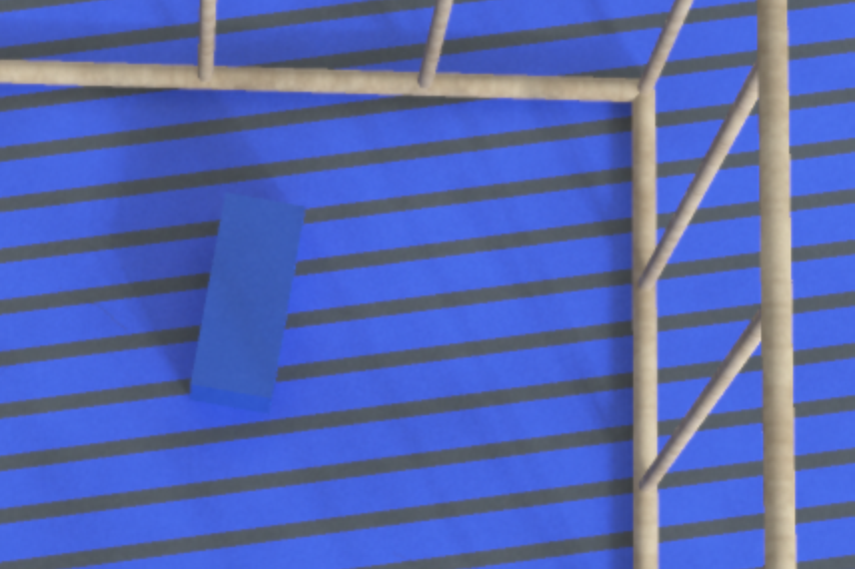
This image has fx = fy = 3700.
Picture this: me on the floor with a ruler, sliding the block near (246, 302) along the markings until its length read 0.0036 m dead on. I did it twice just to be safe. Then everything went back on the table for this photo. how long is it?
About 0.046 m, going by the photo. Is 0.0036 m a typo?
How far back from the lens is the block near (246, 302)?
0.814 m.
